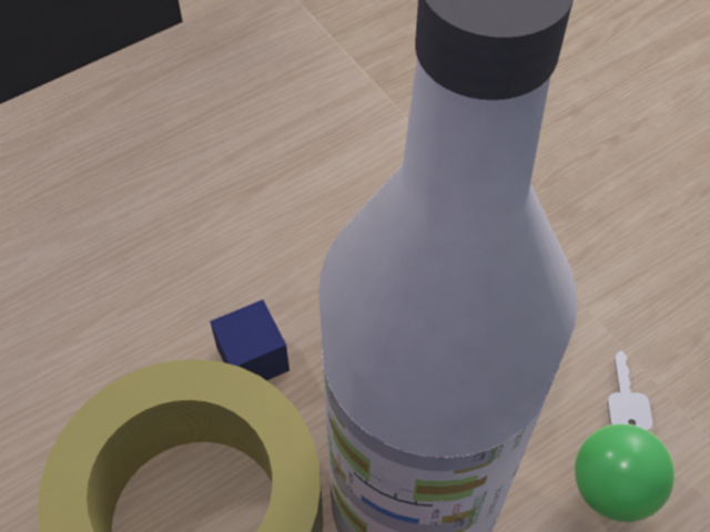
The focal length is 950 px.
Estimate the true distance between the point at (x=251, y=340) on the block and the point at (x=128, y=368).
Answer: 0.069 m
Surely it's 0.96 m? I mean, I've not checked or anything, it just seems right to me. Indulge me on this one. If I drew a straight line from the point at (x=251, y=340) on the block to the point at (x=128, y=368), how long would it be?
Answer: 0.069 m
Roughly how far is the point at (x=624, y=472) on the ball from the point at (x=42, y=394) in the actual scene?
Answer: 0.275 m
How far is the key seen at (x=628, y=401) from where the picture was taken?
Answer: 0.46 m
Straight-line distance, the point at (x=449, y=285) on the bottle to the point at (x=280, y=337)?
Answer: 0.223 m
